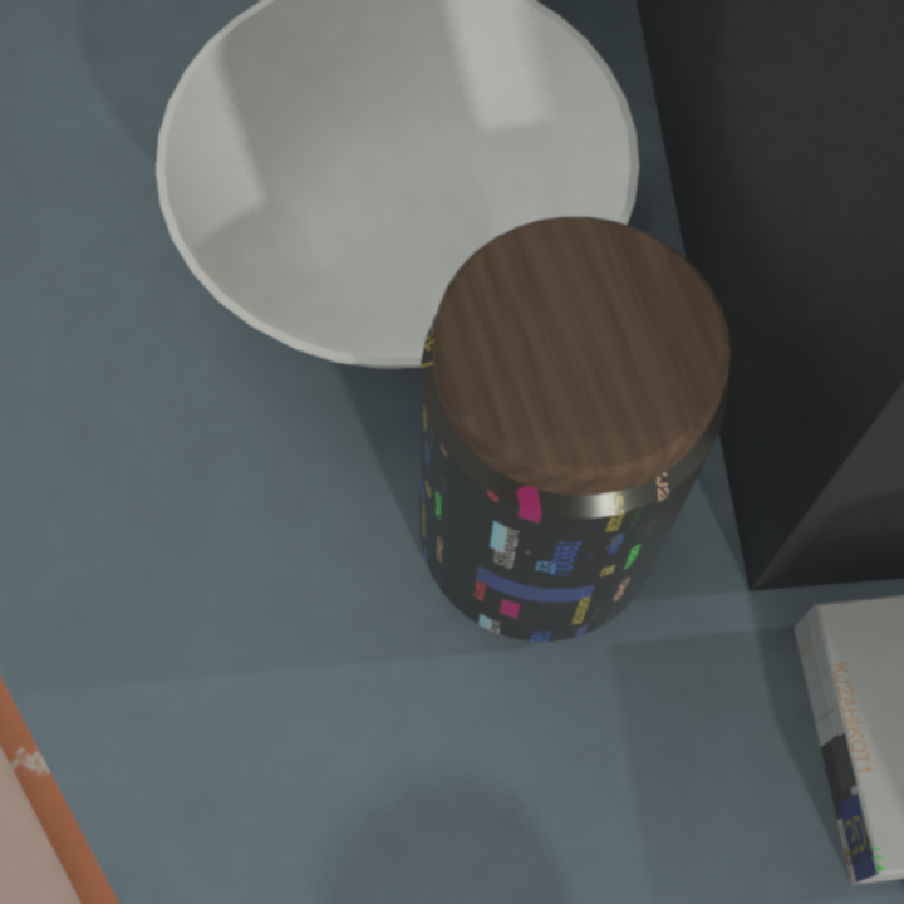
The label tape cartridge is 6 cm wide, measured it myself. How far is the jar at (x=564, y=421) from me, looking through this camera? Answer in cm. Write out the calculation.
Real size ≈ 7.7 cm
Opposite edges: (421, 428), (720, 428)
Size in the image = 720 − 421 = 299 px
Focal length ≈ 1350 px
Distance = focal length × real size / size in the image = 1350 × 7.7 / 299 = 34.8 cm
